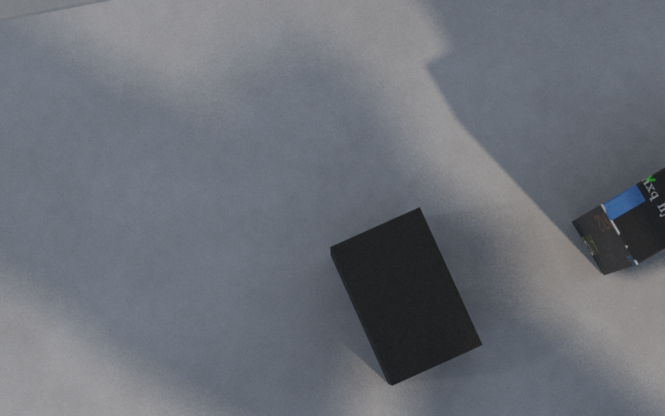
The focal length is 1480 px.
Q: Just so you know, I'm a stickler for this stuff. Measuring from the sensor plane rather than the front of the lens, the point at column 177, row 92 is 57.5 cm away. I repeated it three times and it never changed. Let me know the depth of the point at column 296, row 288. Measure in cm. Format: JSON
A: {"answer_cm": 56.7}
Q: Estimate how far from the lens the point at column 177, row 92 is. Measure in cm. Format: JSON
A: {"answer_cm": 57.5}
